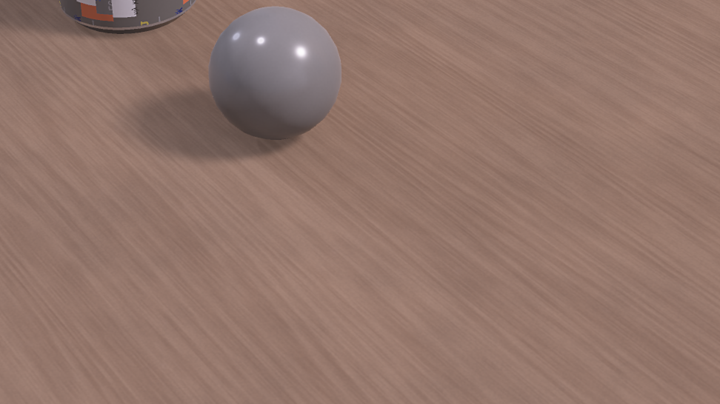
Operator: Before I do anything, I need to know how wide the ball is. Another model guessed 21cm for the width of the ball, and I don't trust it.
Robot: 4.2cm.
